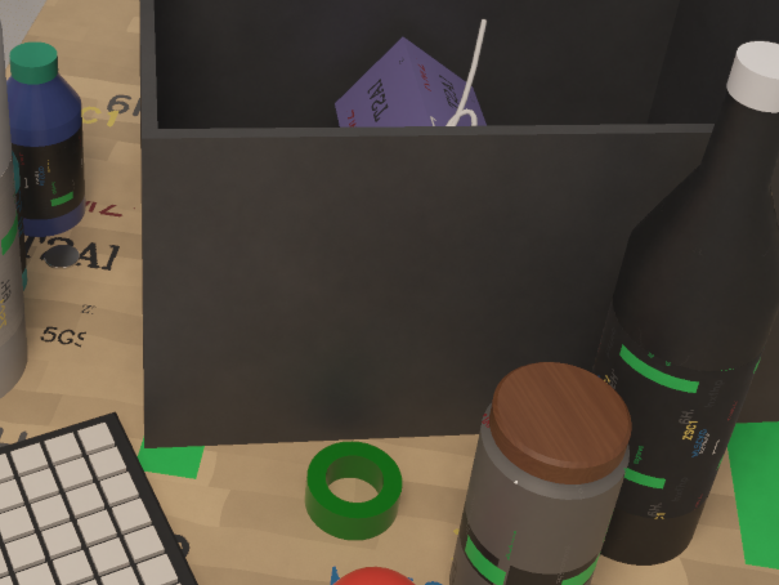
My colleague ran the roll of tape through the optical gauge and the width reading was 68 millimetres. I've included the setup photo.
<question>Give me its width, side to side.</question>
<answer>68 millimetres</answer>
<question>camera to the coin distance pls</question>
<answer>1172 millimetres</answer>
